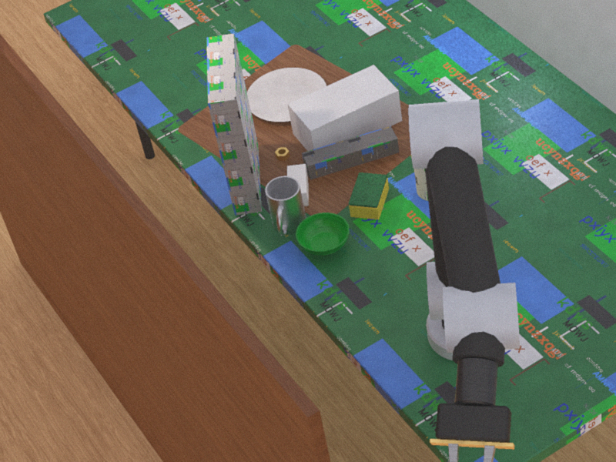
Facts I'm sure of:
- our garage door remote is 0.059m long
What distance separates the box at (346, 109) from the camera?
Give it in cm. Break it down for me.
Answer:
True span ≈ 23.6 cm
Edges: (294, 135), (397, 88)
Span in the image = √((397 − 294)² + (135 − 88)²) = 113 px
Focal length ≈ 1500 px
Distance = focal length × true span / span in the image = 1500 × 23.6 / 113 = 313.3 cm
